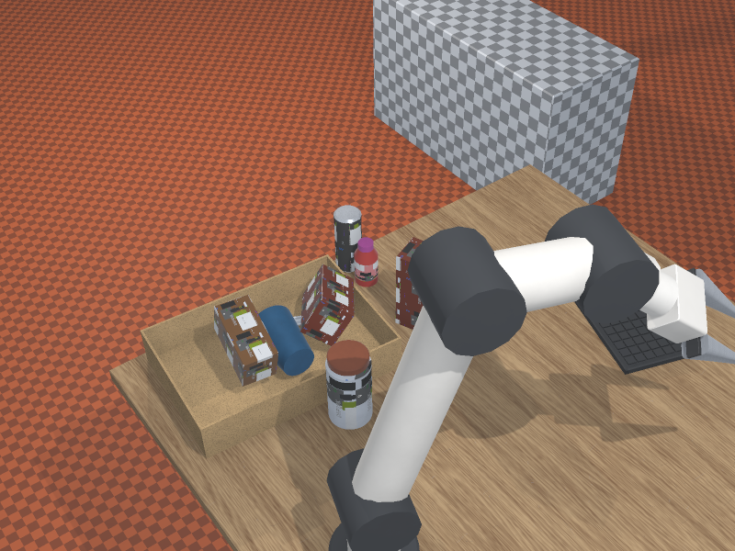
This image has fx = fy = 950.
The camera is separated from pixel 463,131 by 3.06 metres.
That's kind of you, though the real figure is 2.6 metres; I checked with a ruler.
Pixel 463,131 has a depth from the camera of 2.6 metres.
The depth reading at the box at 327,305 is 1.41 metres.
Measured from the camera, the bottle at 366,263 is 1.55 metres away.
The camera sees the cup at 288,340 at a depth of 1.4 metres.
